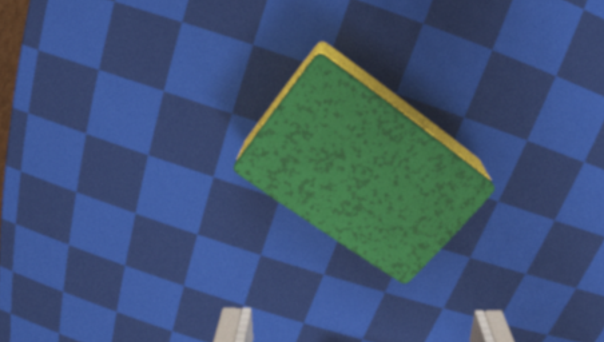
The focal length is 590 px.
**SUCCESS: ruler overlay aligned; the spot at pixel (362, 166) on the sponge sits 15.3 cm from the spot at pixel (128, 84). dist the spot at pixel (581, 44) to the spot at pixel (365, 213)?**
About 16.7 cm

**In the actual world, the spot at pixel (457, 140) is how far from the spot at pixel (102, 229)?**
About 24.5 cm

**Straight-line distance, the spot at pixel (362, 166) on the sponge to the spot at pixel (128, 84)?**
15.3 cm

